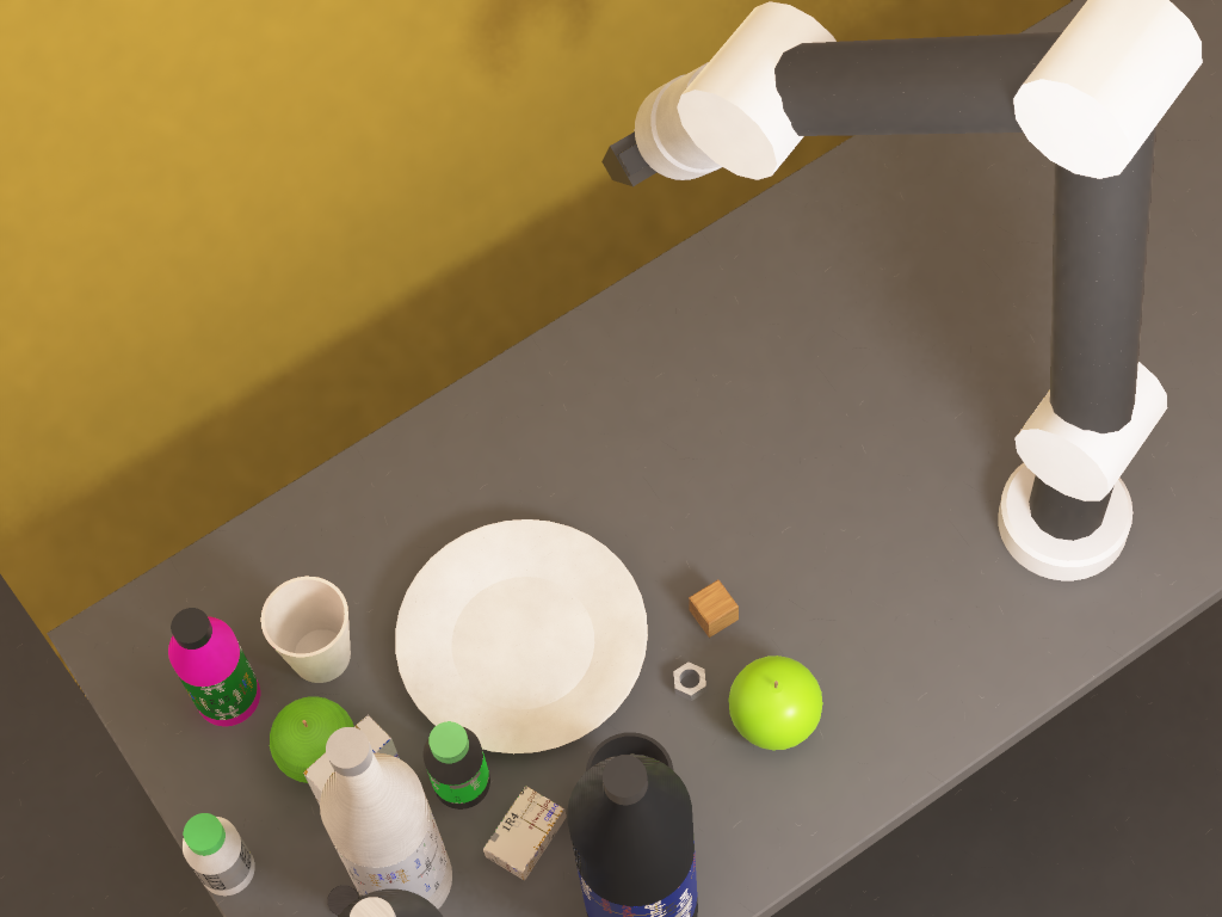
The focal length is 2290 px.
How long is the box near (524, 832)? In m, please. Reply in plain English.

Maybe 0.06 meters.

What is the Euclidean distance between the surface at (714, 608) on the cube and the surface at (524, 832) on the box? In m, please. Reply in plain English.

I get 0.24 meters.

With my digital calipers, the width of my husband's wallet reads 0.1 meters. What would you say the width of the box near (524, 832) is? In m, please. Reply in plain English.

Somewhere near 0.04 meters.

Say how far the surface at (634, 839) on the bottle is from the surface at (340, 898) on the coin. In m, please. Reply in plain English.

That's roughly 0.36 meters.

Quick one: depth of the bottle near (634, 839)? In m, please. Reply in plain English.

It's 1.56 meters away.

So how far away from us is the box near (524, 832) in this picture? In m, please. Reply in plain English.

Maybe 1.82 meters.

